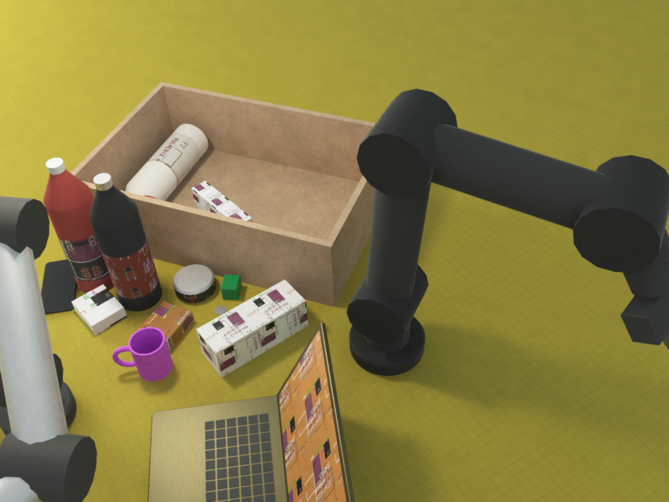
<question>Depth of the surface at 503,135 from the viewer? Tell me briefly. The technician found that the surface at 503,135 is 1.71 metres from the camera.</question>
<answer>The stated value is 1.71 metres.</answer>
